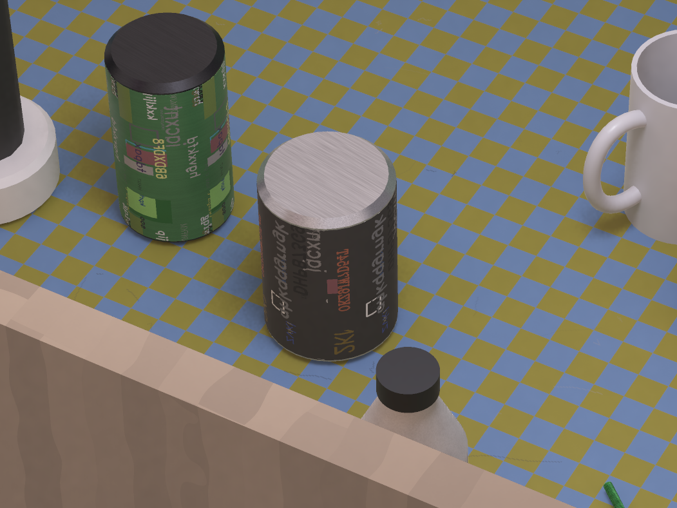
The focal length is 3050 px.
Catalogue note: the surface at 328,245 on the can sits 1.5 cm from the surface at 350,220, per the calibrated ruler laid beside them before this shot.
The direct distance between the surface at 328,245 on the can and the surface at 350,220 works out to 1.5 cm.
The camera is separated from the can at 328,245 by 130.5 cm.
